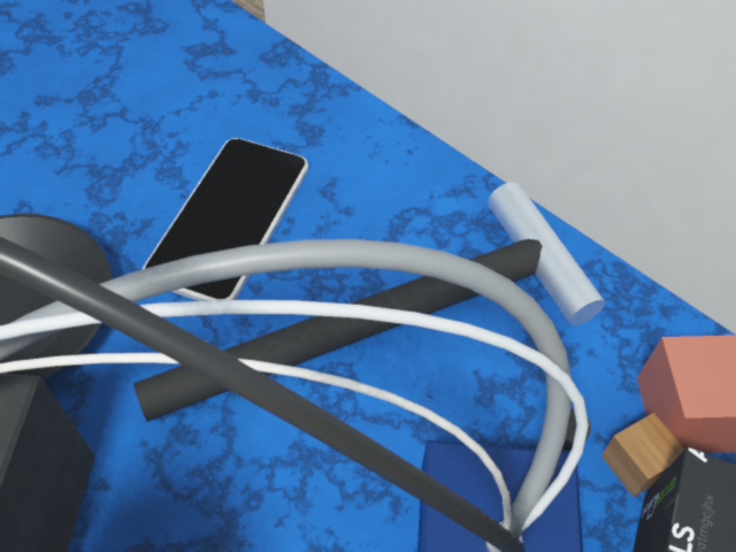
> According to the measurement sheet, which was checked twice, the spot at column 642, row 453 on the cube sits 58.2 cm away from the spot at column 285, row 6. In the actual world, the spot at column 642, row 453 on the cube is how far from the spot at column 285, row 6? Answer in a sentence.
The segment joining the spot at column 642, row 453 on the cube and the spot at column 285, row 6 has a length of 58.2 cm.
